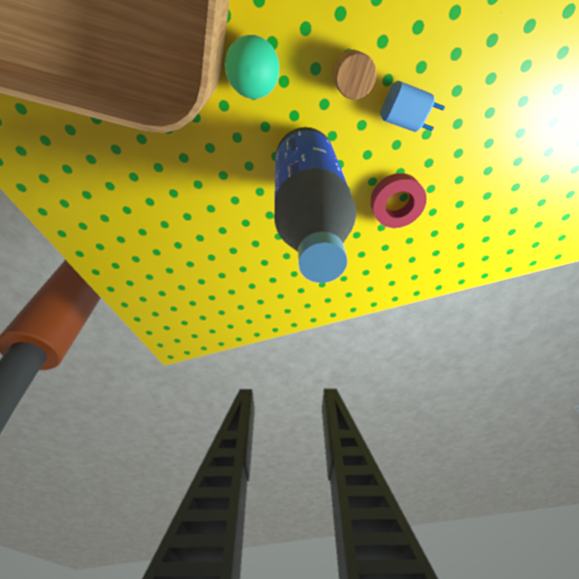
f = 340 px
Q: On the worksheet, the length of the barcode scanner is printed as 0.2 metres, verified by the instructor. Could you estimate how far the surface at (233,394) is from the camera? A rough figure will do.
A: 2.07 metres
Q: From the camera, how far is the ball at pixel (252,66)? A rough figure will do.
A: 0.27 metres
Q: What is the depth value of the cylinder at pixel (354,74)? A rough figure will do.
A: 0.29 metres
